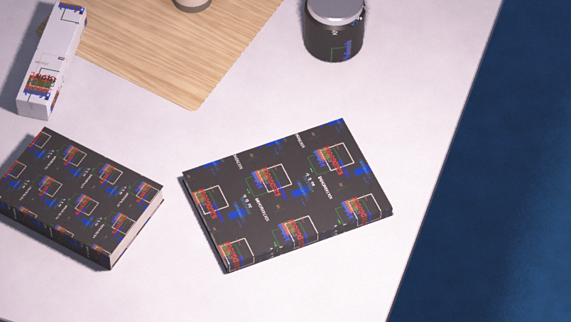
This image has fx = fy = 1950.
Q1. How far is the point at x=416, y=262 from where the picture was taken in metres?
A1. 3.42 m

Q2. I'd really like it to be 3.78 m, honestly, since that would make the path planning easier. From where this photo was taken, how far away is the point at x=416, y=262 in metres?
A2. 3.42 m

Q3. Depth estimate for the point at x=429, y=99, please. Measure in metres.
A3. 2.82 m

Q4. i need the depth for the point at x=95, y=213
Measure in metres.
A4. 2.66 m

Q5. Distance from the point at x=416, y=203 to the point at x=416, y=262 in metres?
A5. 0.72 m

